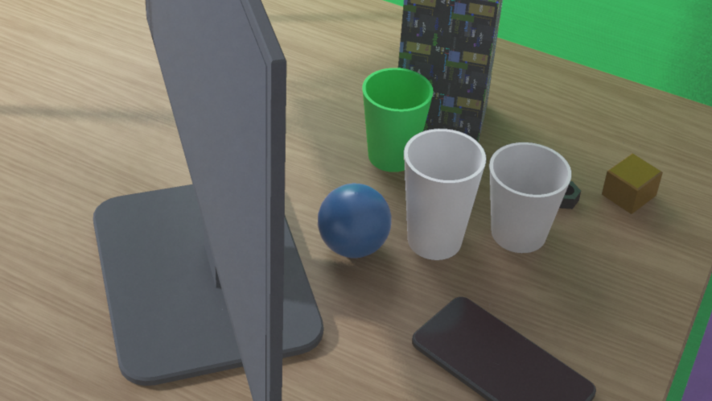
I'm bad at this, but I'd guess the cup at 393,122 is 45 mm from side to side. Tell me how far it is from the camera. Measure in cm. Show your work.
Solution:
Physical size ≈ 5.8 cm
Edge pixels: (365, 122), (426, 117)
Apparent size = √((426 - 365)² + (122 - 117)²) = 61 px
Focal length ≈ 1170 px
Depth = focal length · physical size / apparent size = 1170 · 5.8 / 61 = 111.2 cm
